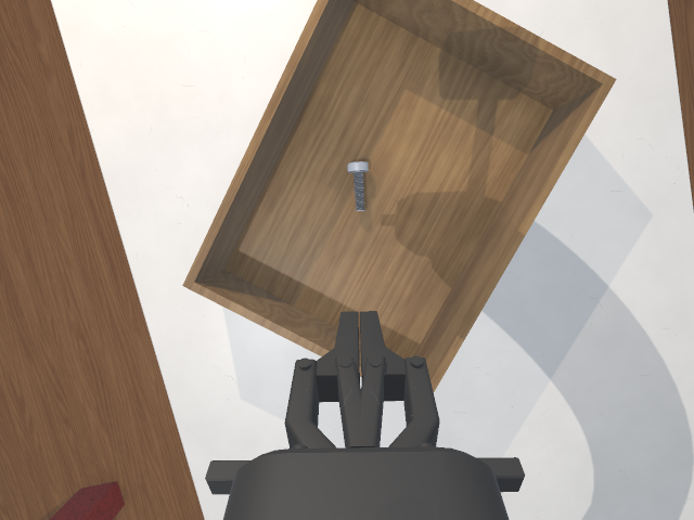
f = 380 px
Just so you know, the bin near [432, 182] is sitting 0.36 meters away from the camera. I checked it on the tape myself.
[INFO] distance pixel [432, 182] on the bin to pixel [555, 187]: 0.118 meters
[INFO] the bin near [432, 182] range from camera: 0.36 meters
